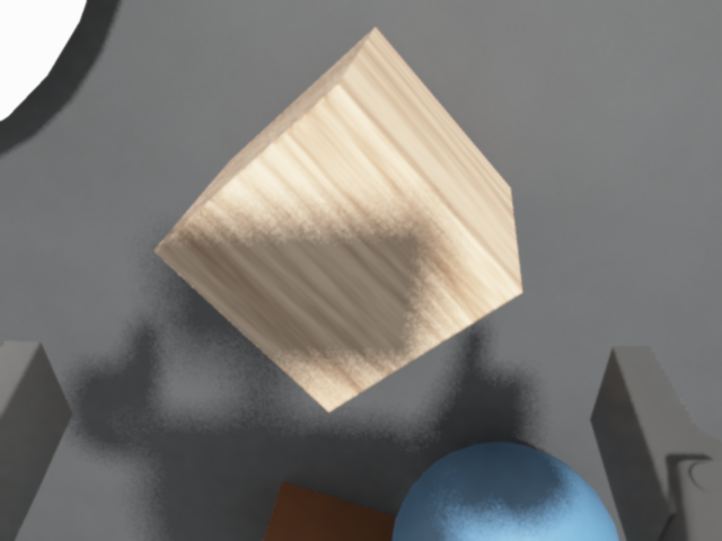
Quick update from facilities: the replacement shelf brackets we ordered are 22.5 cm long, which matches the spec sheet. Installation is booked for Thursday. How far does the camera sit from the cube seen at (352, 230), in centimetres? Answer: around 14.2 cm
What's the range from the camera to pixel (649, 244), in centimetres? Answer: around 19.6 cm
